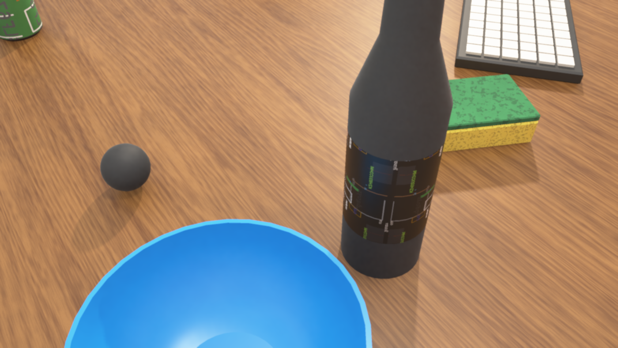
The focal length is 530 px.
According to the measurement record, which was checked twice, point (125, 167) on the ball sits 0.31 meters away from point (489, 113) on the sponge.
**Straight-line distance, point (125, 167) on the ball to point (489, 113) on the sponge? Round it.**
0.31 meters

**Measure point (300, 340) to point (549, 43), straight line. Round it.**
0.44 meters

